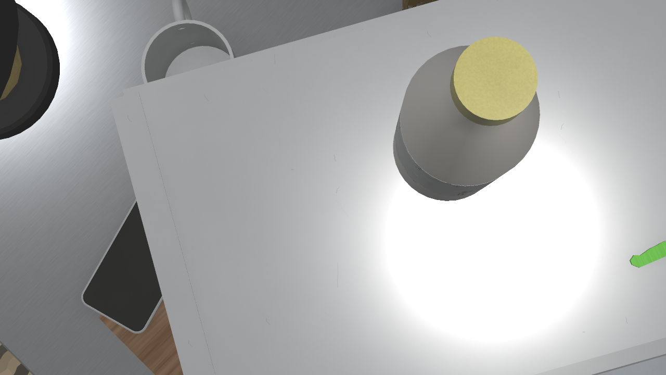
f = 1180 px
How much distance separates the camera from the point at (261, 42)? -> 113.5 cm.
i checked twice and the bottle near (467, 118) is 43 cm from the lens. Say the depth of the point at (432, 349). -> 63.4 cm.
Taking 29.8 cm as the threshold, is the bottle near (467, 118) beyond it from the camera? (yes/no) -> Yes.
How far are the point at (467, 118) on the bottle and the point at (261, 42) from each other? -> 71 cm.
